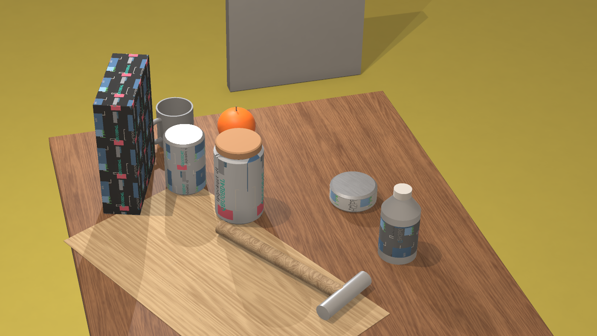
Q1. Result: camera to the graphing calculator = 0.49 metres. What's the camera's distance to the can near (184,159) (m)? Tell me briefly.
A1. 1.96 metres, roughly.

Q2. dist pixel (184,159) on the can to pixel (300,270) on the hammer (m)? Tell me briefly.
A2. Close to 0.31 metres.

